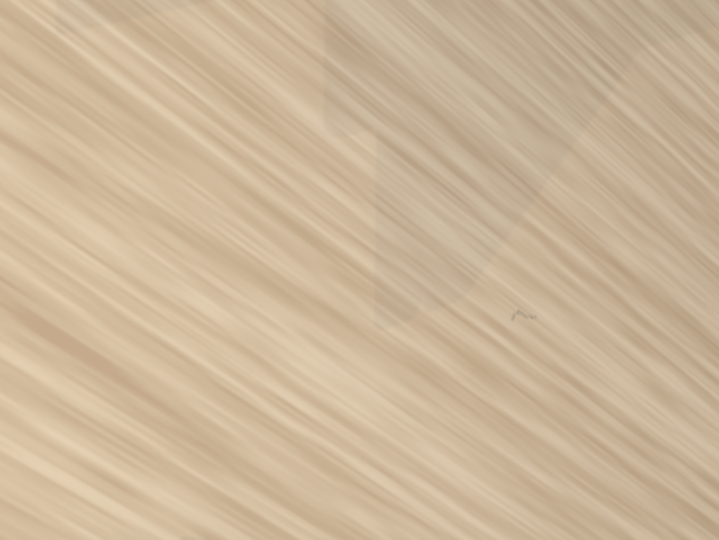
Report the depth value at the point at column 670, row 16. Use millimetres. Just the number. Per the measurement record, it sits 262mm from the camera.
262
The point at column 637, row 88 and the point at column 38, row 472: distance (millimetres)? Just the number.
158
